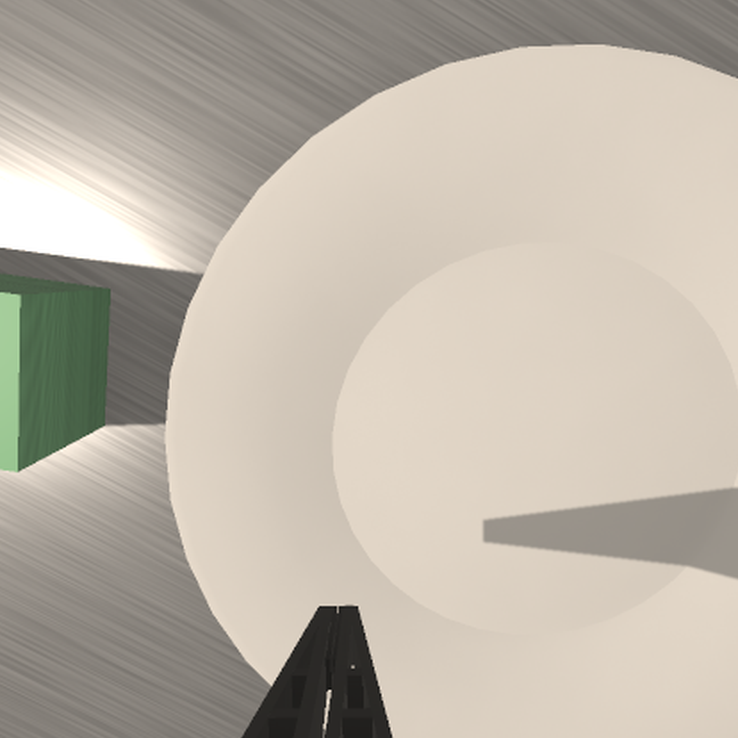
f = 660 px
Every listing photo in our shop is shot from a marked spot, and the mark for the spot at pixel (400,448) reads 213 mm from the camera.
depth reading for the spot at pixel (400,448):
213 mm
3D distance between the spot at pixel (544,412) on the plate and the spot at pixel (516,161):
75 mm
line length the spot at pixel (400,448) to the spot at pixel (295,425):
35 mm
